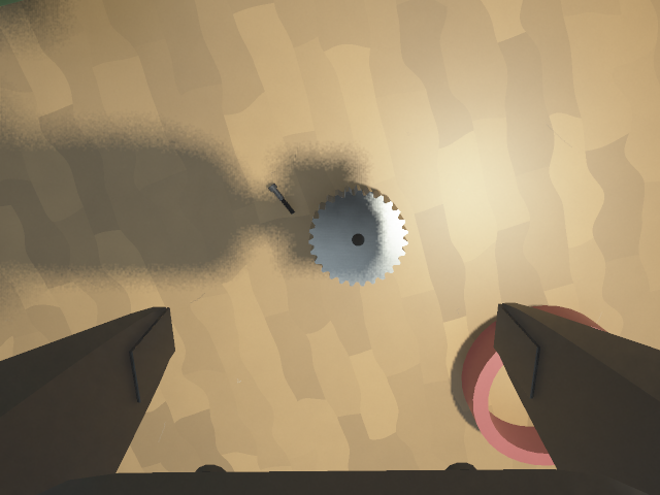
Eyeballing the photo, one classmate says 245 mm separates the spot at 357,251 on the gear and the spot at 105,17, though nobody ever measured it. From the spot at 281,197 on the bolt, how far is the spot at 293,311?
About 70 mm.
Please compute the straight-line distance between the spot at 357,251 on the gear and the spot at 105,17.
approx 175 mm
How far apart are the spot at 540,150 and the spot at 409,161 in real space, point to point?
Estimated: 70 mm.
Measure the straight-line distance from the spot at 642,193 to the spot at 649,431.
Roughly 208 mm in a straight line.
